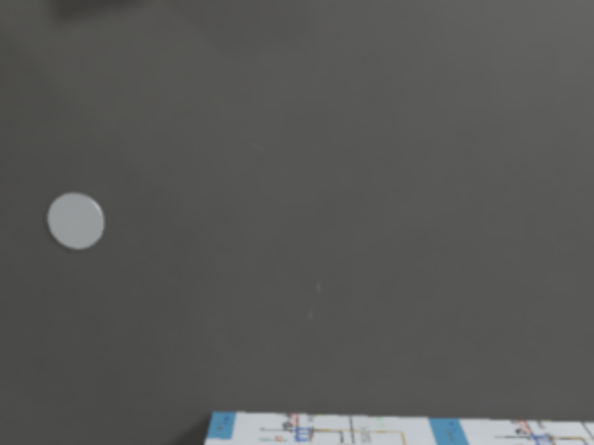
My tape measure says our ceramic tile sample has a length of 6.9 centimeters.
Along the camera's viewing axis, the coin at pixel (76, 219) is 23.7 centimeters out.
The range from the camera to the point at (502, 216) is 23.7 centimeters.
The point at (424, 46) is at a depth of 22.5 centimeters.
